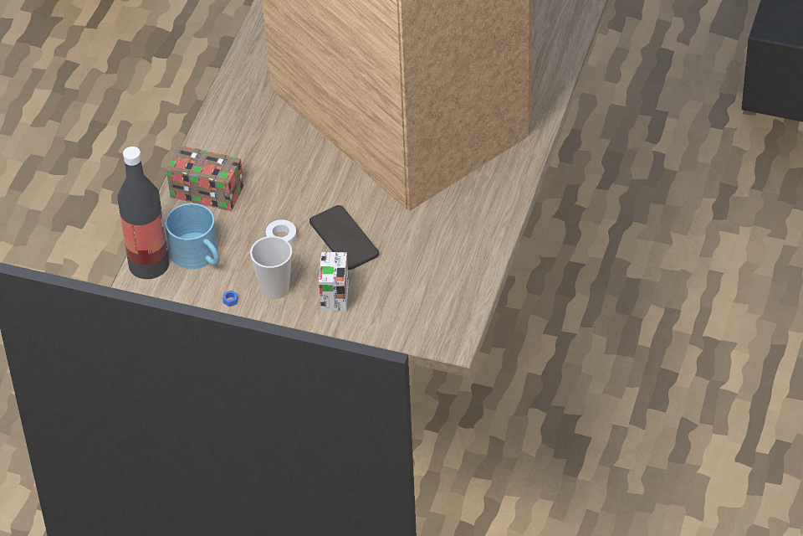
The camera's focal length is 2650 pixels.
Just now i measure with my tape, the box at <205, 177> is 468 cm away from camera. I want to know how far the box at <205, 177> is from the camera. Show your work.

Distance = 468.0 cm, as given
Answer: 468.0 cm
